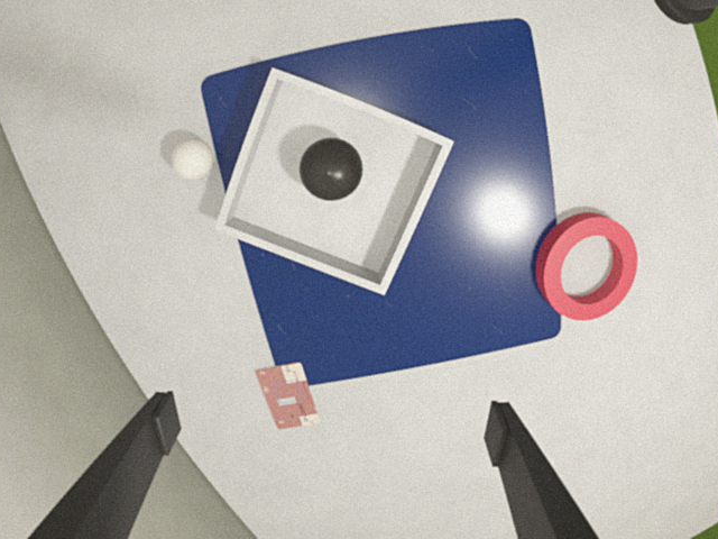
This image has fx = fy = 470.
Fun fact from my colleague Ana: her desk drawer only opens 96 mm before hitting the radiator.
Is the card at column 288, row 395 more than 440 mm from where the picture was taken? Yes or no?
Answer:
Yes.
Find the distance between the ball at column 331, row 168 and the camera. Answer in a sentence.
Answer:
Along the camera's viewing axis, the ball at column 331, row 168 is 382 mm out.
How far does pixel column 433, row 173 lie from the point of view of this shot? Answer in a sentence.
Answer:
Measured from the camera, pixel column 433, row 173 is 405 mm away.
